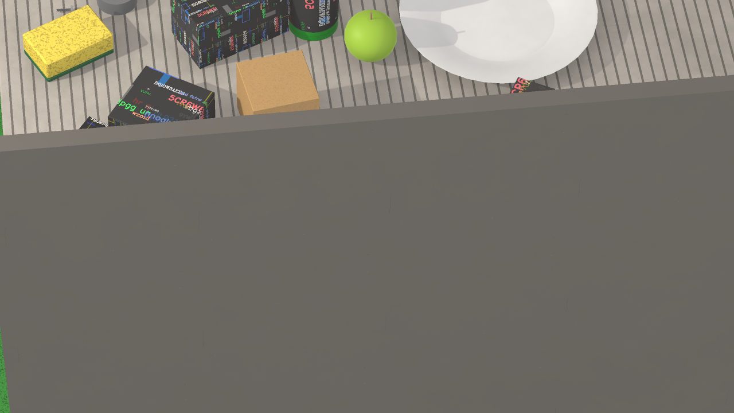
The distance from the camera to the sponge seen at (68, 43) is 3.76 m.
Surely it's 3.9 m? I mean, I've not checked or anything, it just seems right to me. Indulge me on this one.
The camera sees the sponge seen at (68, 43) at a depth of 3.76 m.
